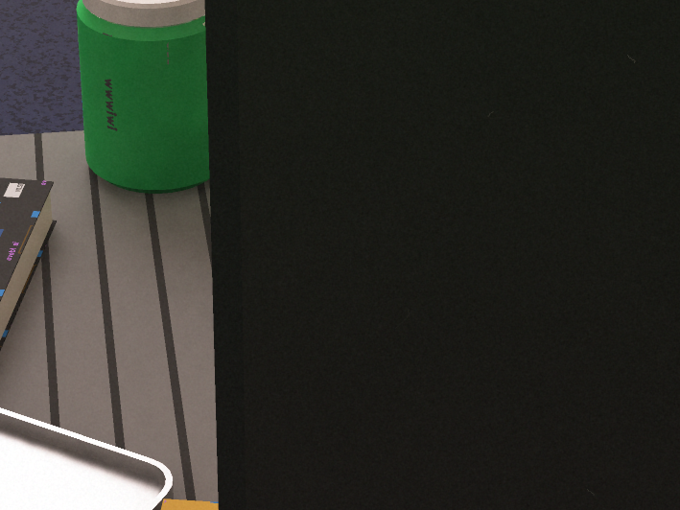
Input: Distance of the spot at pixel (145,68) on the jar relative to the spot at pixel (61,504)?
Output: approximately 0.291 meters
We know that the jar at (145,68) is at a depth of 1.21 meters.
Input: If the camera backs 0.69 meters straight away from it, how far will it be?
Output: 1.9 meters
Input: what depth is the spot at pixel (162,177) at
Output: approximately 1.249 meters
